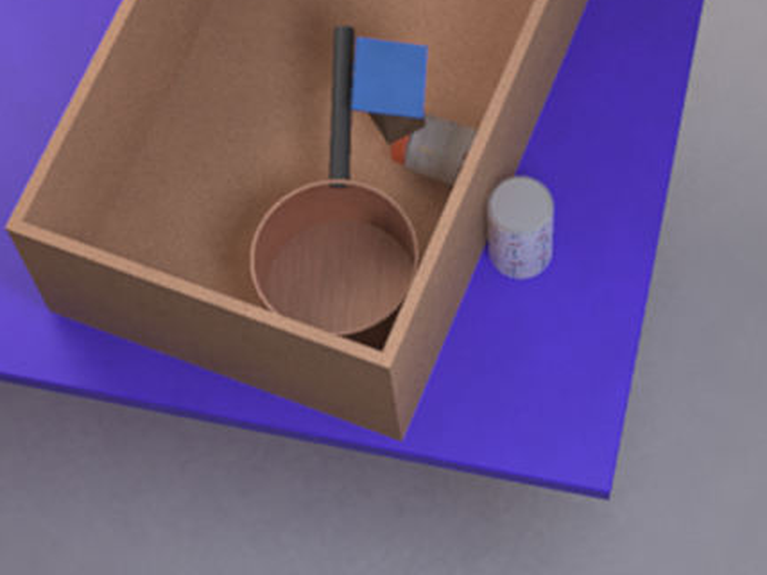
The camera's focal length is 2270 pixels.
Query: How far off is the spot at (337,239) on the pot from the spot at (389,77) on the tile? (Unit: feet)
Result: 0.6
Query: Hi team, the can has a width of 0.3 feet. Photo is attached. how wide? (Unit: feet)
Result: 0.3
